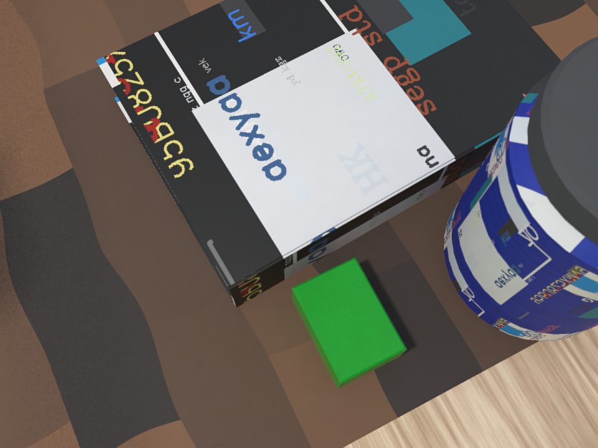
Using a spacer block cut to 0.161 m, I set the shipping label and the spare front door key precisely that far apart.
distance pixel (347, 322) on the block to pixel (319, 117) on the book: 0.09 m
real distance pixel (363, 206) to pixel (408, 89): 0.061 m
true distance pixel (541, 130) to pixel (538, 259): 0.044 m
